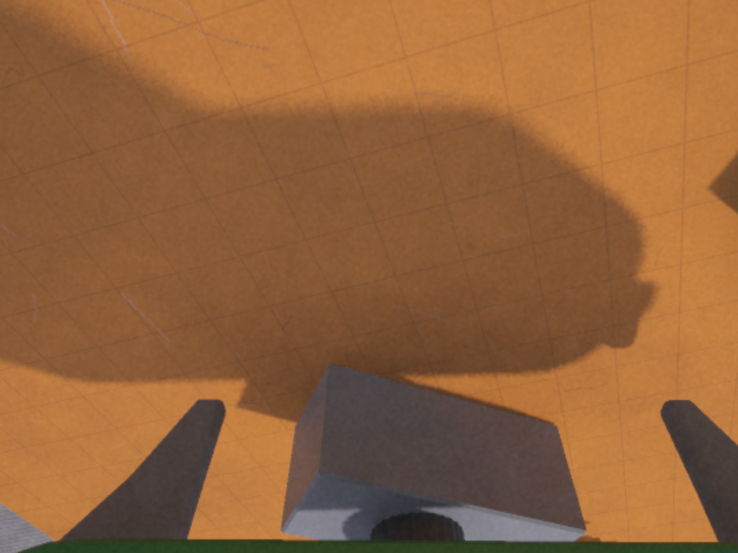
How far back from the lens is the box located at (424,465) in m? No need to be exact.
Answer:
About 0.14 meters
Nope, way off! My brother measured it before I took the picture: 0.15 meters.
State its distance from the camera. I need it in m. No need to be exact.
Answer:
0.15 meters
